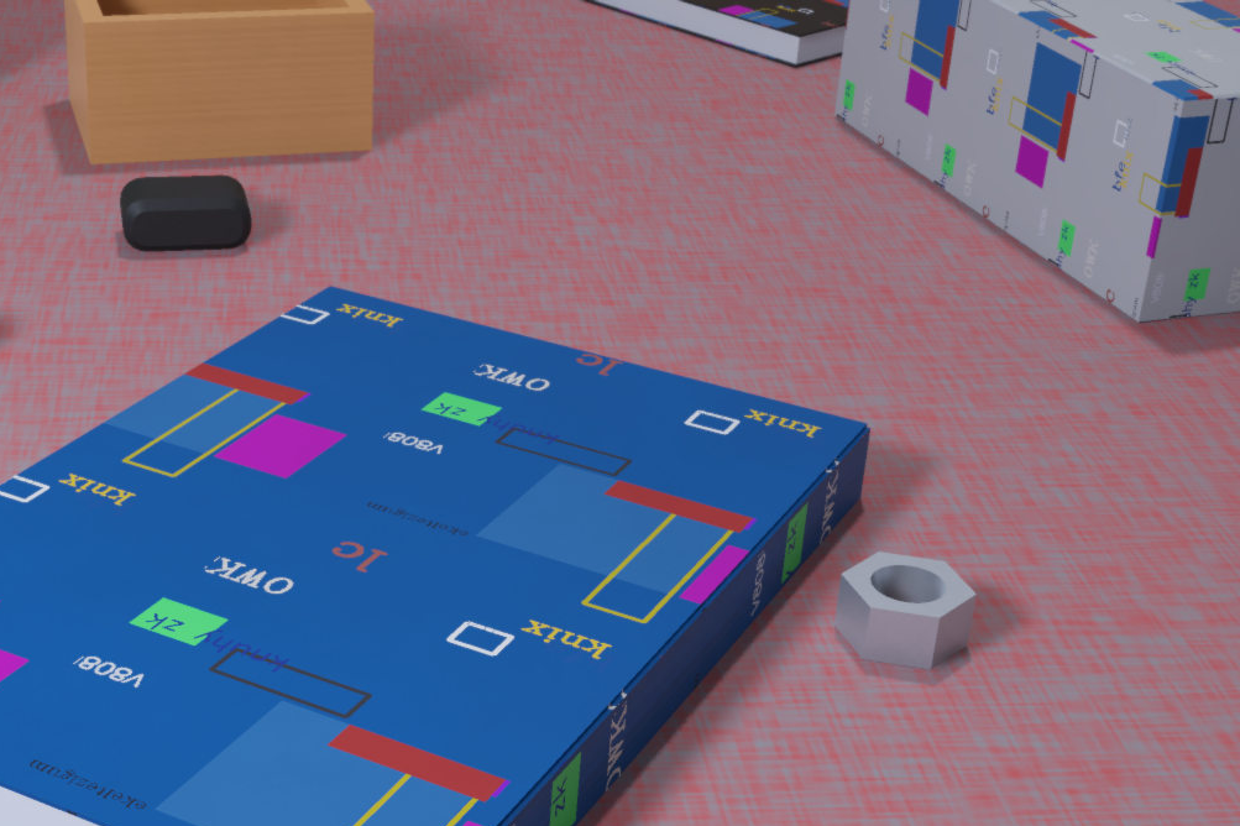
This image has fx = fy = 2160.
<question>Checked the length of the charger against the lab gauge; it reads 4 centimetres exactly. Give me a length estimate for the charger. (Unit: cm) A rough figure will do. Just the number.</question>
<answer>4</answer>
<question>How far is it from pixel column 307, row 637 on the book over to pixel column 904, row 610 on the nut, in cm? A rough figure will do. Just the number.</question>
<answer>14</answer>
